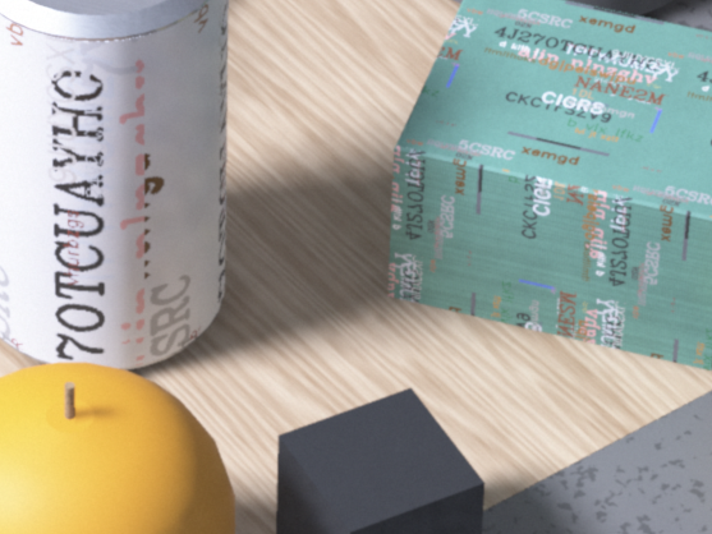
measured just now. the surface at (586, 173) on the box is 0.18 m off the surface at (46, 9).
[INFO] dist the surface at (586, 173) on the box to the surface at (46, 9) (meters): 0.18
